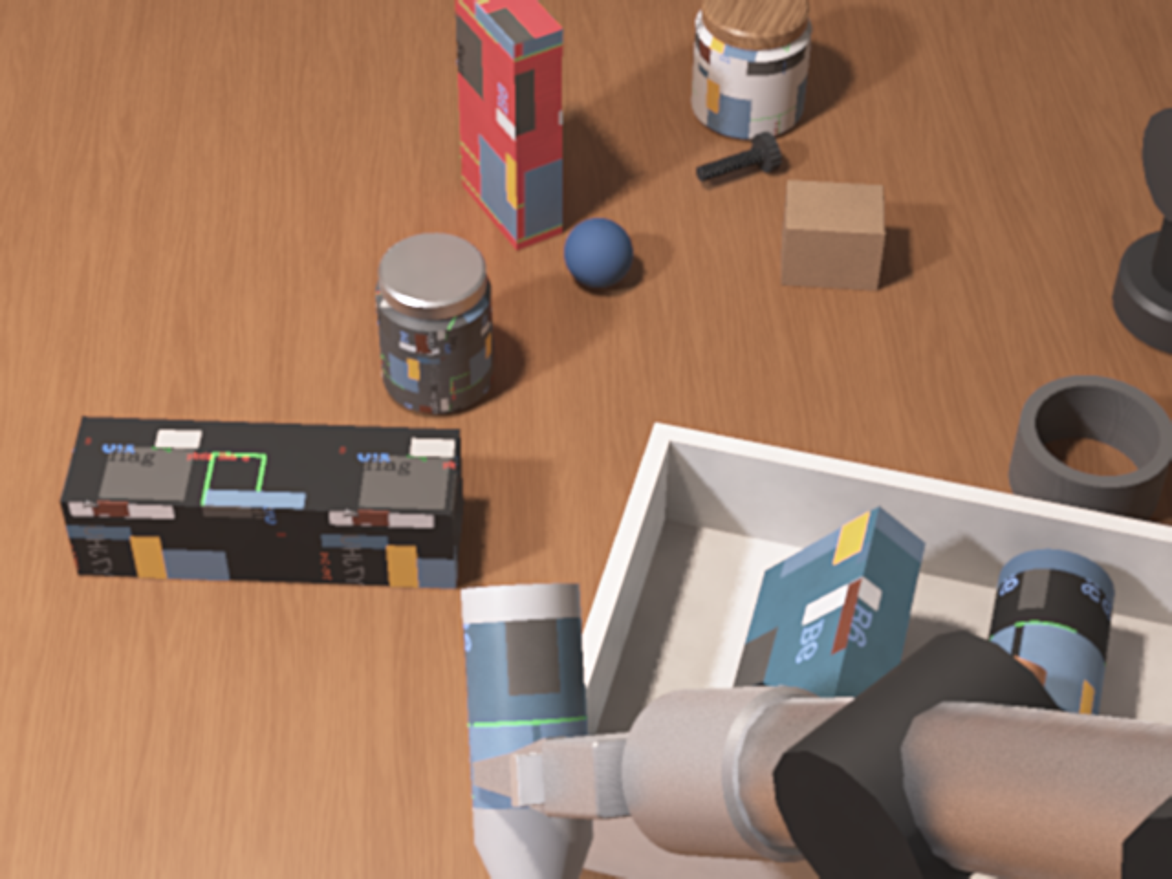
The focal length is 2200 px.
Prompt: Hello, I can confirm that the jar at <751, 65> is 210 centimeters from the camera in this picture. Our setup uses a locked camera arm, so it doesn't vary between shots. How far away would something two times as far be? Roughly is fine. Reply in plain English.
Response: It works out to 420 centimeters.

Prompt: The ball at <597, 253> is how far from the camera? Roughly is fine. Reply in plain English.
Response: 198 centimeters from the camera.

